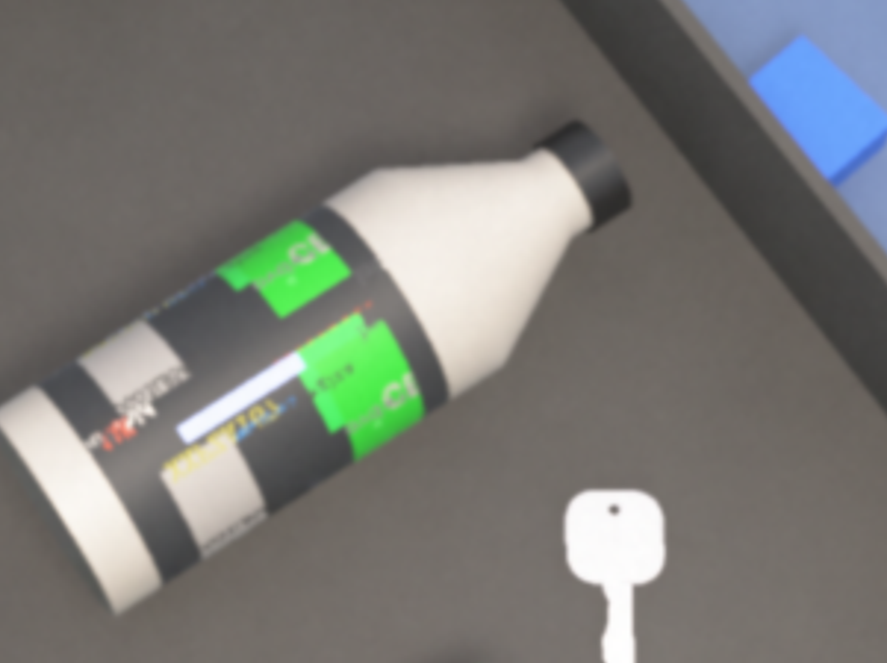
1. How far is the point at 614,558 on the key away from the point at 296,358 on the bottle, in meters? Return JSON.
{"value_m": 0.114}
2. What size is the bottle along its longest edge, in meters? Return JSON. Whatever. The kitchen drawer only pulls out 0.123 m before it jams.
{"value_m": 0.19}
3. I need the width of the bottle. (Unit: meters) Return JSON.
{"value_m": 0.064}
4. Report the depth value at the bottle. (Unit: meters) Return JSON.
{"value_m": 0.885}
